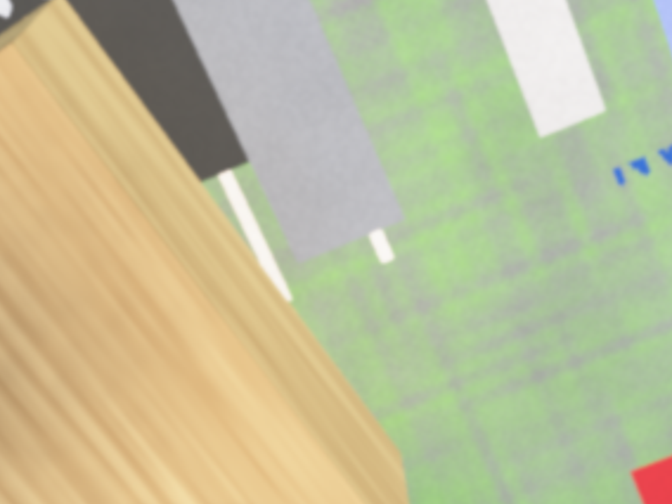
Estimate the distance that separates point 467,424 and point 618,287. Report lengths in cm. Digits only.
2.8
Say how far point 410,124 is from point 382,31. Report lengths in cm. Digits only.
1.2
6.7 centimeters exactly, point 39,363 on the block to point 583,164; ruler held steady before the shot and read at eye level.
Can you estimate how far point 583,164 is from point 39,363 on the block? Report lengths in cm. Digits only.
6.7
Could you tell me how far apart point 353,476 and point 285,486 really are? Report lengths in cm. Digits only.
0.8
